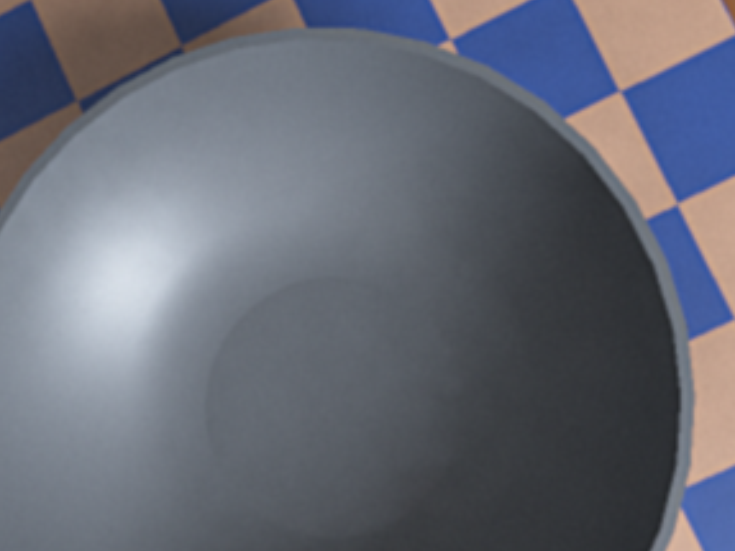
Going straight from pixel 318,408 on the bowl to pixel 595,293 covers 8.4 centimeters.
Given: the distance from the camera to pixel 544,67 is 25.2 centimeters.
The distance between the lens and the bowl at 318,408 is 23.8 centimeters.
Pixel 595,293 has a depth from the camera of 21 centimeters.
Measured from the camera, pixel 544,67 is 25.2 centimeters away.
